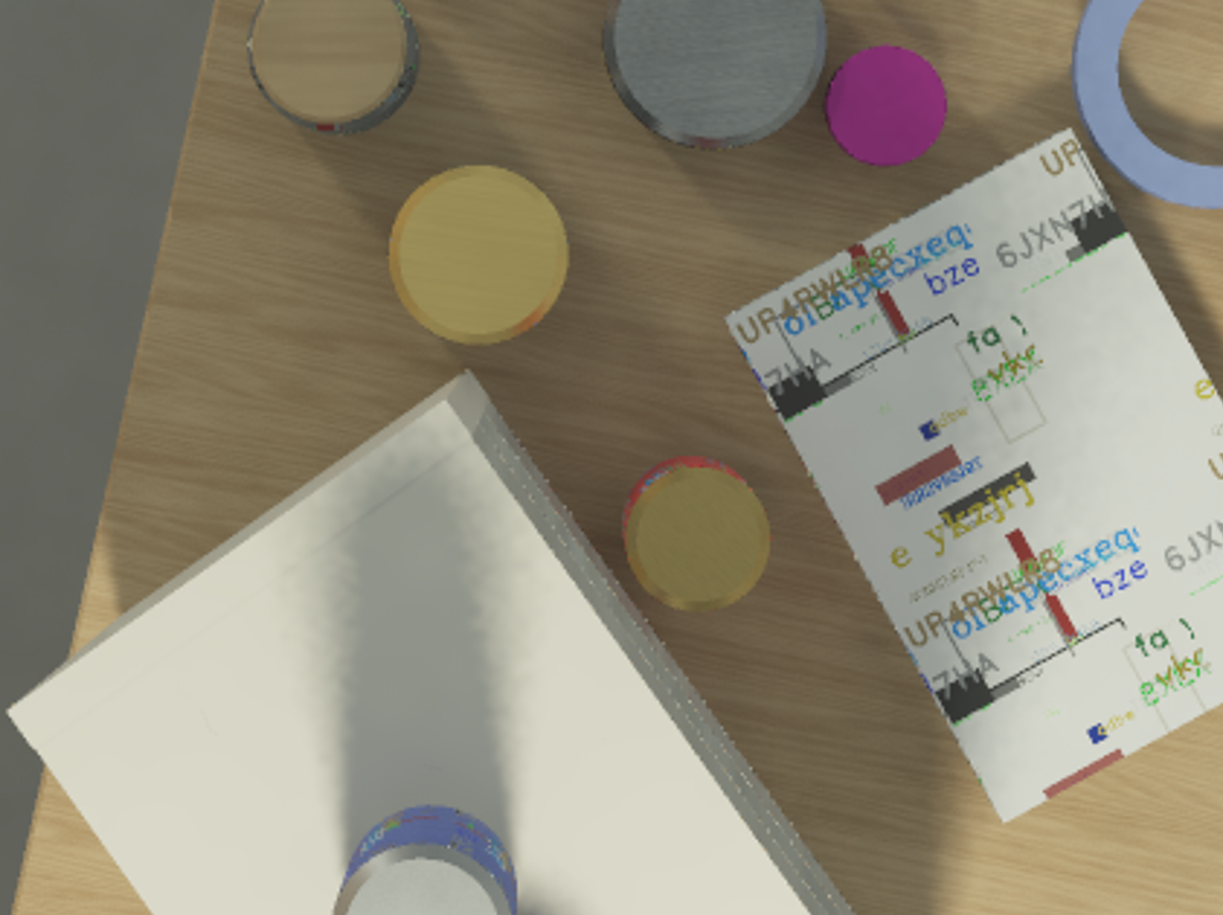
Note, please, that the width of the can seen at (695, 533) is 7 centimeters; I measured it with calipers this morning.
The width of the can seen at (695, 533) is 7 centimeters.
